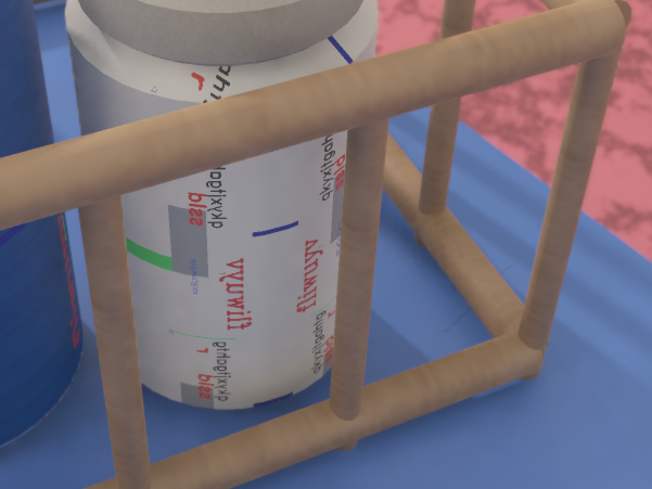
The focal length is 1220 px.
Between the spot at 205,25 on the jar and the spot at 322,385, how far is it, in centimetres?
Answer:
11.6 cm.
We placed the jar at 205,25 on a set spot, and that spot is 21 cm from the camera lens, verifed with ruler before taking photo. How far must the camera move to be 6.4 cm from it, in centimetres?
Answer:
14.6 cm.
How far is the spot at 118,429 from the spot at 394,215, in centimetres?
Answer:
12.3 cm.
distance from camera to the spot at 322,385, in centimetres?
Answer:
29.8 cm.
